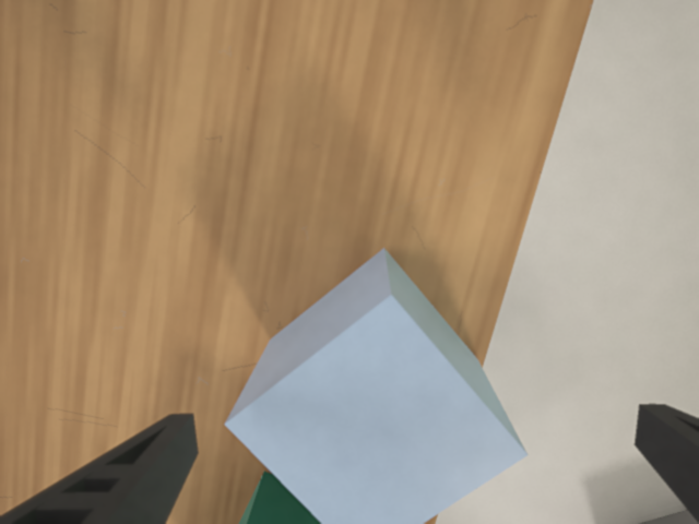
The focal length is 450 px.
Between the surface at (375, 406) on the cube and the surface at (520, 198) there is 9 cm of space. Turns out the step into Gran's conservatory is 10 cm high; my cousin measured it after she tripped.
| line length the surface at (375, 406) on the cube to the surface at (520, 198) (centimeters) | 9 |
